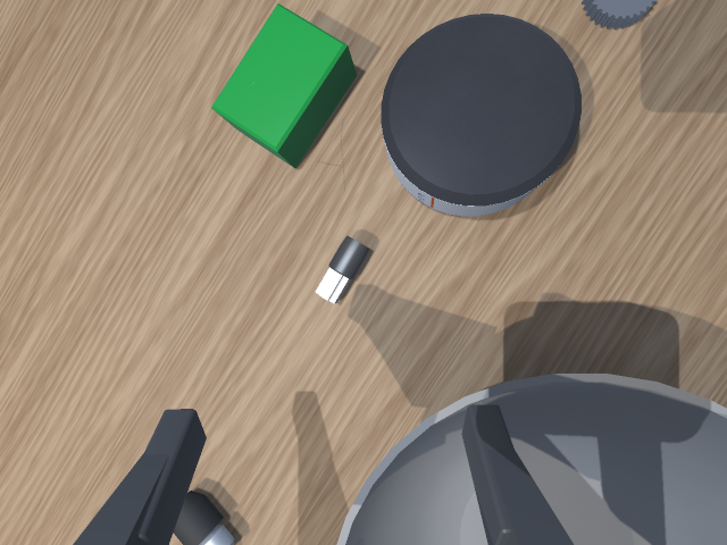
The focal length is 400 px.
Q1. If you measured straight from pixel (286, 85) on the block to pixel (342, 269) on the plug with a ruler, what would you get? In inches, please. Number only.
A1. 3.6

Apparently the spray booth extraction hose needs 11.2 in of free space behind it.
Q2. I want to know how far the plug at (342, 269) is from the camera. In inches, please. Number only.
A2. 7.8

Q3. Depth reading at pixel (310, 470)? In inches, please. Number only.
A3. 8.3

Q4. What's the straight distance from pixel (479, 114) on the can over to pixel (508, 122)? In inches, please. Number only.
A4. 0.5

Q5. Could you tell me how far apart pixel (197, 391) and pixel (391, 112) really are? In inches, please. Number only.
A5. 7

